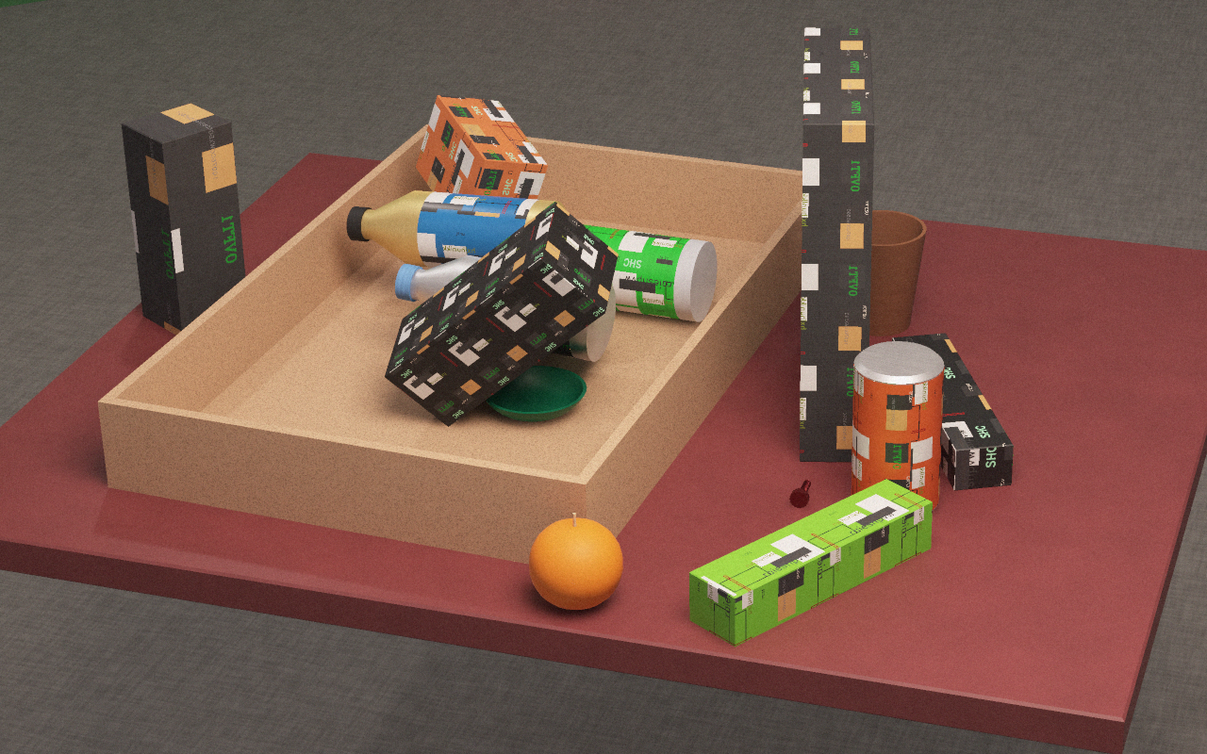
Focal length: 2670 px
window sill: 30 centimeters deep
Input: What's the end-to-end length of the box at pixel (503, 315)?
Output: 20 centimeters
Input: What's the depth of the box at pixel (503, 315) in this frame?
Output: 205 centimeters
